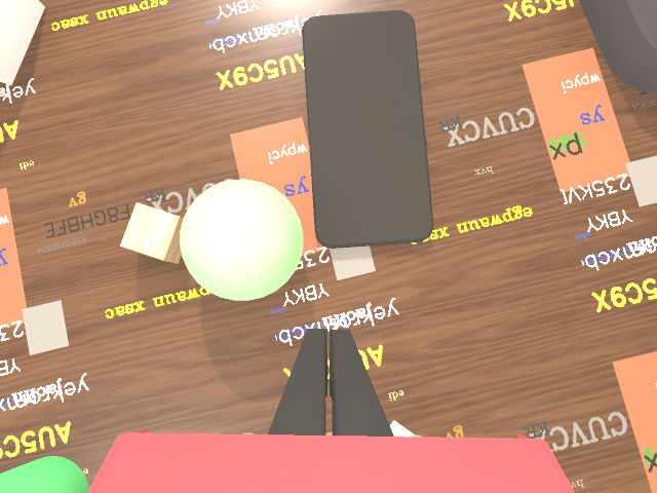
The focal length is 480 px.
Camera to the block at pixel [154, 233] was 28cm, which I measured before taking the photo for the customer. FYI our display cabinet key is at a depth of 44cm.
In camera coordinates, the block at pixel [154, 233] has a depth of 28cm.
